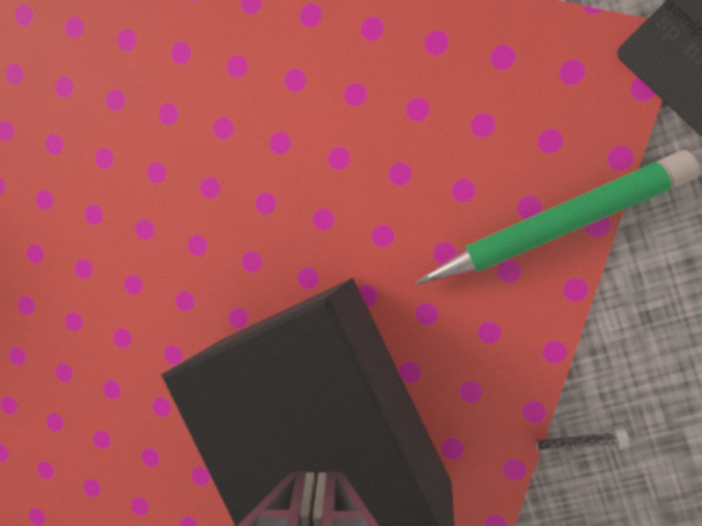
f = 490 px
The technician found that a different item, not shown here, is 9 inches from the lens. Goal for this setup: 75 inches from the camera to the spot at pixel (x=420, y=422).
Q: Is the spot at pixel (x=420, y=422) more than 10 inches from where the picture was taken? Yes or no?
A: No
